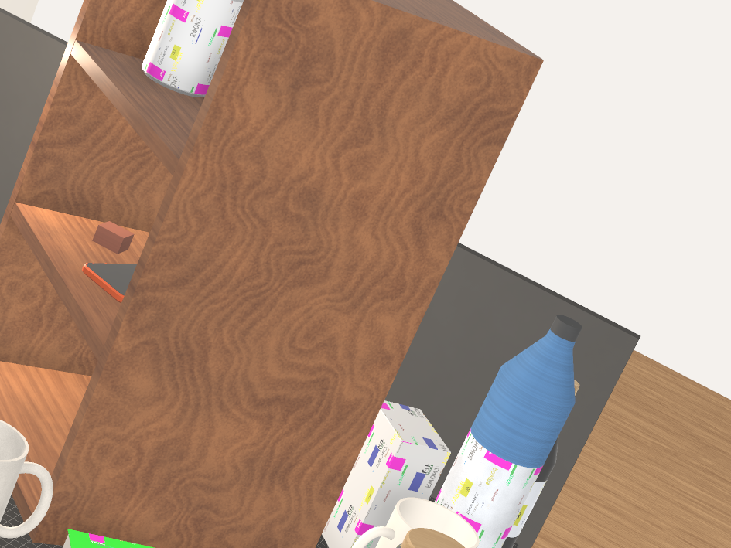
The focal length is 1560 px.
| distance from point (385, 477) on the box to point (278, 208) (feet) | 1.2 |
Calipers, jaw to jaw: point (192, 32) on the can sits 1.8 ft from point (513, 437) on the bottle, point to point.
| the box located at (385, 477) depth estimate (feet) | 5.3 |
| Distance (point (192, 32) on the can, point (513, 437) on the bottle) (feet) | 1.8 |
